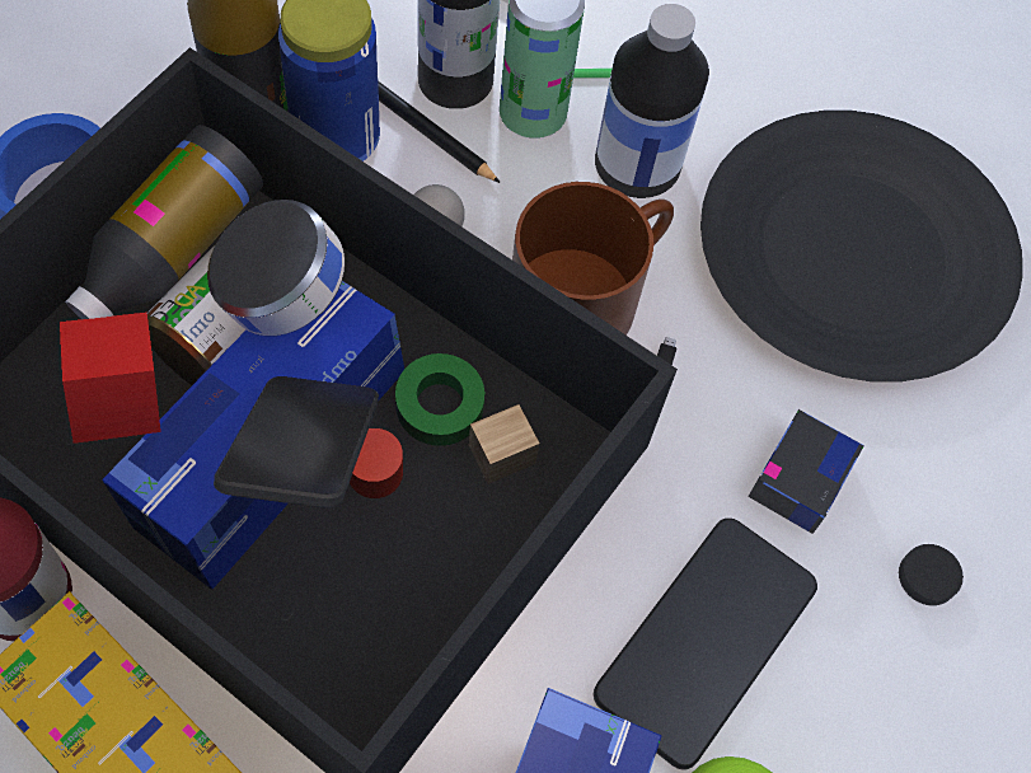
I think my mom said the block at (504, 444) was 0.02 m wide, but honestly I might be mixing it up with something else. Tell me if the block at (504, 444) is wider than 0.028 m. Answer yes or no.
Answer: Yes.
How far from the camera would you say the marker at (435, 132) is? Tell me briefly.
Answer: Seen from the camera, the marker at (435, 132) lies at a depth of 1.047 m.
